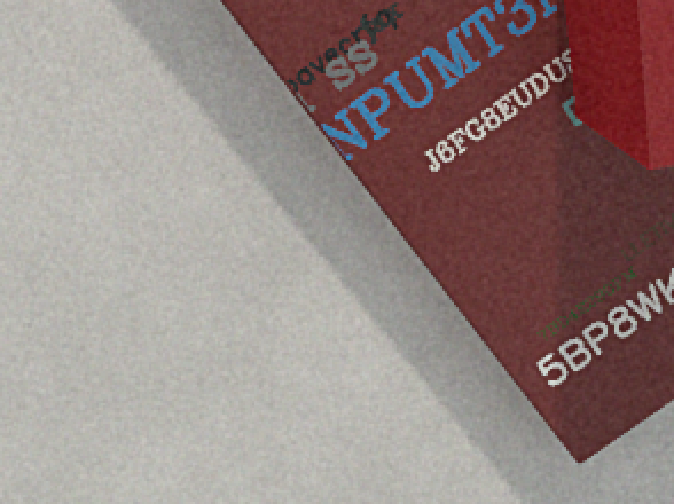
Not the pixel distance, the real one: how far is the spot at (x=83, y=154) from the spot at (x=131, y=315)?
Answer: It comes to 0.045 m.
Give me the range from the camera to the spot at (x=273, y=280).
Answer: Around 0.277 m.
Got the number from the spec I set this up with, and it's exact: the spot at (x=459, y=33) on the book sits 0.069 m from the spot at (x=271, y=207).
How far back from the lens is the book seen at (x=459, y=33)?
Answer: That's 0.239 m.
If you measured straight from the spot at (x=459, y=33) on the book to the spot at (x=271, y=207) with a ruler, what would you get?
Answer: According to the information above, 0.069 m.
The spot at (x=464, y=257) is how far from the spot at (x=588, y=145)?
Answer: 0.043 m
